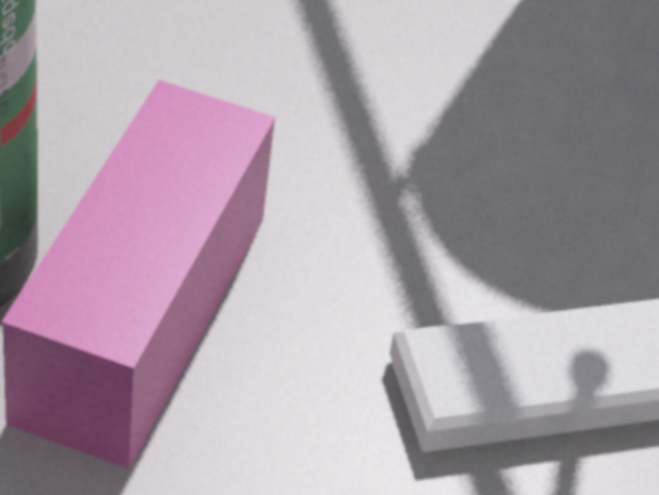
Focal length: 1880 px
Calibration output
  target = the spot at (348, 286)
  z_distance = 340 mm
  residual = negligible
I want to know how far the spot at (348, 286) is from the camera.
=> 340 mm
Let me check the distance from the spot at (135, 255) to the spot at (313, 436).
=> ~44 mm
